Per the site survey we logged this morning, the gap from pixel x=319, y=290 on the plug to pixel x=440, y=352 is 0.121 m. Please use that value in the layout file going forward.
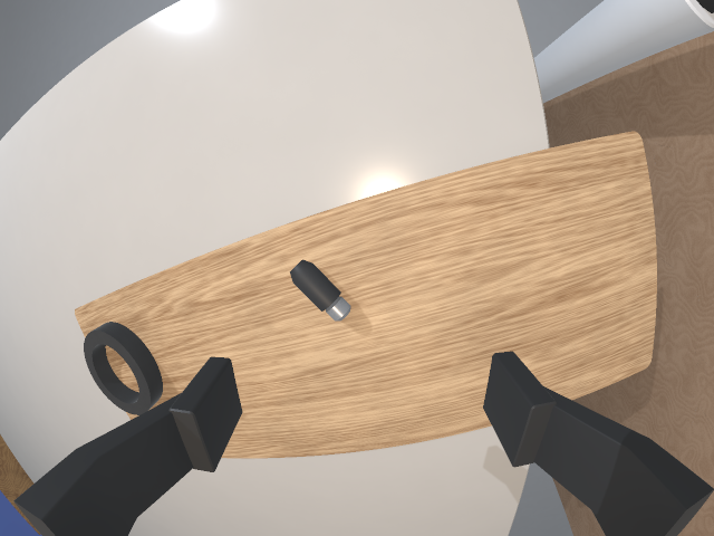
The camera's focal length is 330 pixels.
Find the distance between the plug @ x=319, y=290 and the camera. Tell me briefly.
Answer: 0.257 m from the camera.
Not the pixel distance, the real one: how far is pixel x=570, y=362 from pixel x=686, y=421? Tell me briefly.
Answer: I get 0.45 m.
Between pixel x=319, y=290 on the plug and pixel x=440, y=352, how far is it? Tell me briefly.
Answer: 0.121 m
